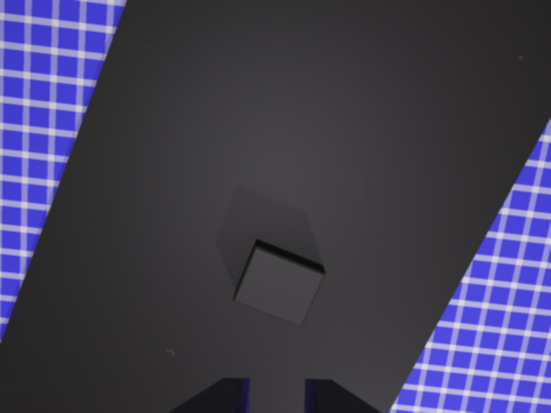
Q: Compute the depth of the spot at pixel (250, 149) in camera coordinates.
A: Roughly 215 mm.
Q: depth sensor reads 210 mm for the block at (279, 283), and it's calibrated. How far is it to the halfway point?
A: Going by the figure you gave, it's 105 mm.
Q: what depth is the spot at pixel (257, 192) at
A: Depth: 218 mm.
